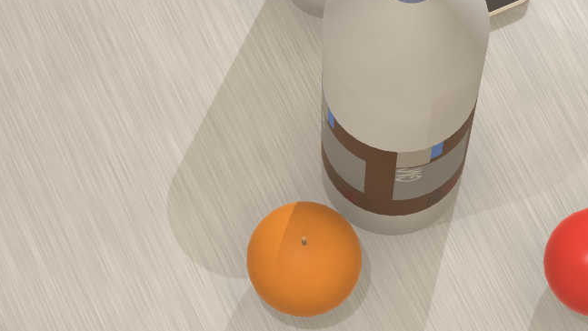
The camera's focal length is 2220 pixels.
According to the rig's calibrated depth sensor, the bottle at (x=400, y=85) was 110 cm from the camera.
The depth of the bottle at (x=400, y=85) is 110 cm.
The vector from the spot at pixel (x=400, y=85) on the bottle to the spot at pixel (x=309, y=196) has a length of 23.8 cm.
